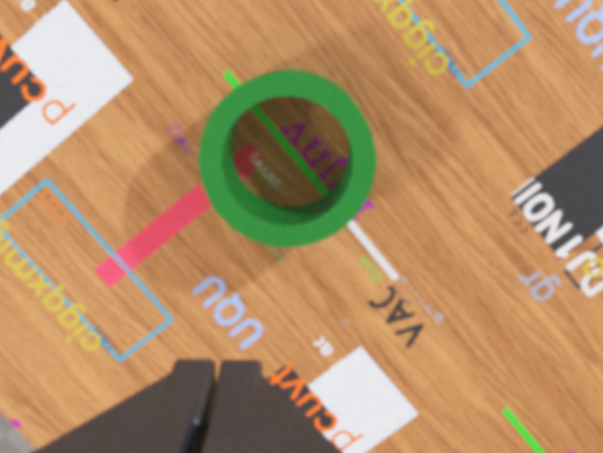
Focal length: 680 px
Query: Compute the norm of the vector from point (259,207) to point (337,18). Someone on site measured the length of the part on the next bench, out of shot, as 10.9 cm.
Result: 12.7 cm
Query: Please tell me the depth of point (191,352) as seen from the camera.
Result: 47.5 cm
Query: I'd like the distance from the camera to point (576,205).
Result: 44.2 cm
